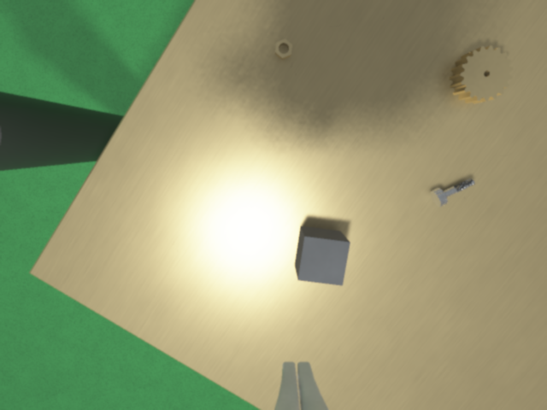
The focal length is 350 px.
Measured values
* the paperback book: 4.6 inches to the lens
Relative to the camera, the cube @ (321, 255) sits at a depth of 13.7 inches.
